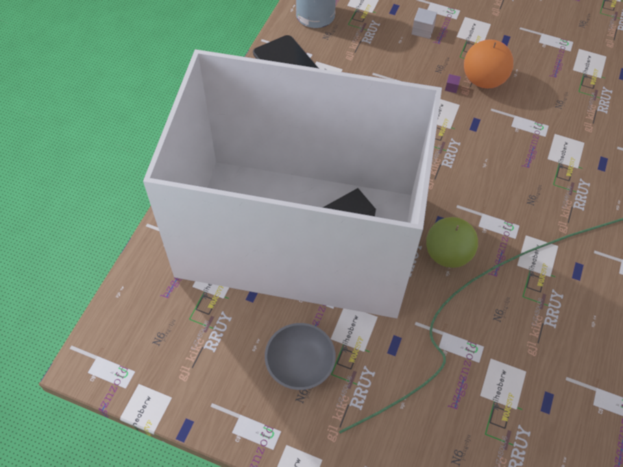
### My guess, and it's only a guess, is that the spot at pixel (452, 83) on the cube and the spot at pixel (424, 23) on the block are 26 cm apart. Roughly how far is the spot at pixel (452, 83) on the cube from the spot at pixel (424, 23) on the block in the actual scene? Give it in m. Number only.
0.128

